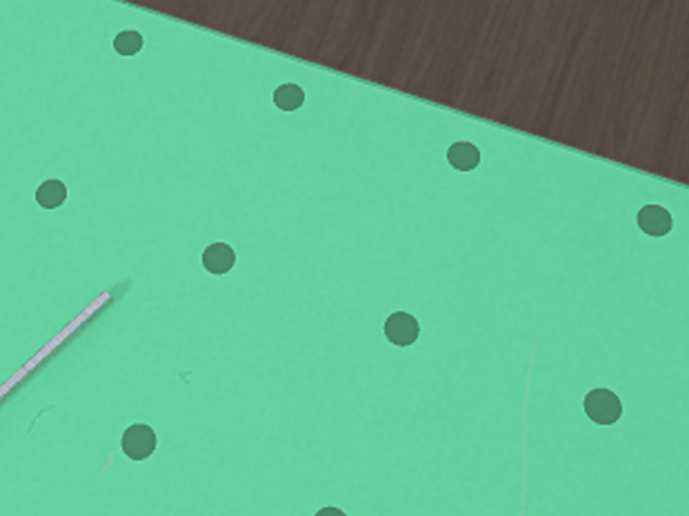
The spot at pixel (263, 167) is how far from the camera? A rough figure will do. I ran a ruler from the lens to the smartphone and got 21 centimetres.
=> 24 centimetres.
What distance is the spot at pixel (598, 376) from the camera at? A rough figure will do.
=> 23 centimetres.
